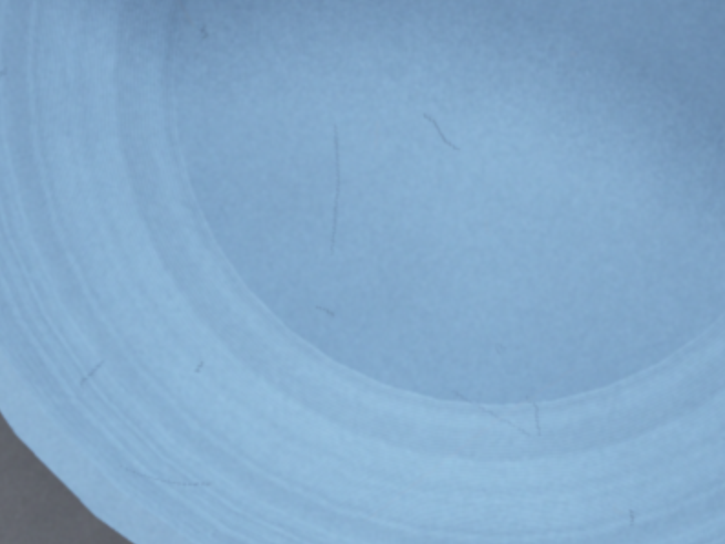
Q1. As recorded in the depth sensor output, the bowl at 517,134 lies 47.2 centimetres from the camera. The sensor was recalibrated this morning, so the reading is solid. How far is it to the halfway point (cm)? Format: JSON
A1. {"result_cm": 23.6}

